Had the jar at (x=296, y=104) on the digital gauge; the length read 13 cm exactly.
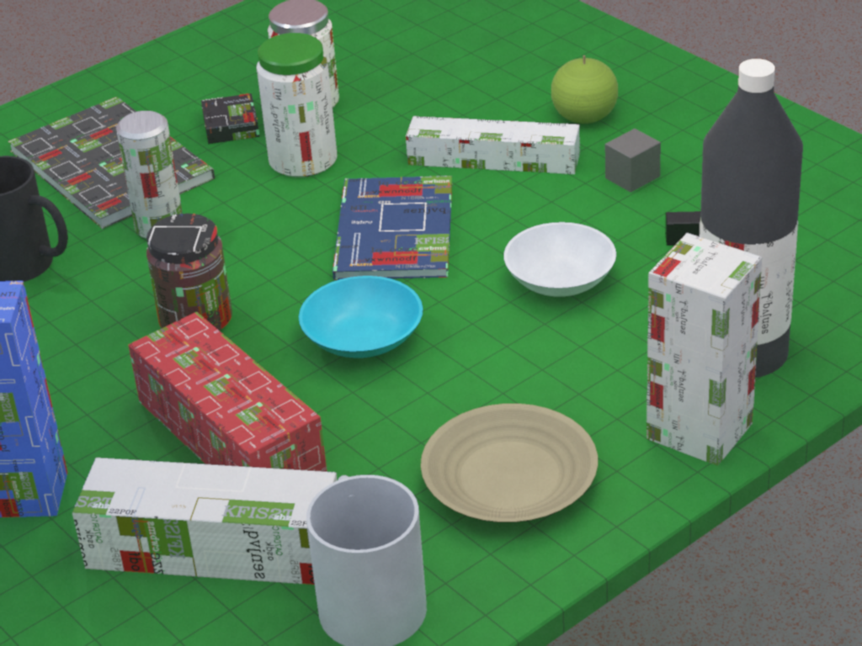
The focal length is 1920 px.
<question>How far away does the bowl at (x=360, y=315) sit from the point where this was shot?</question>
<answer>~157 cm</answer>
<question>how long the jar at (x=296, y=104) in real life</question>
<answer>13 cm</answer>
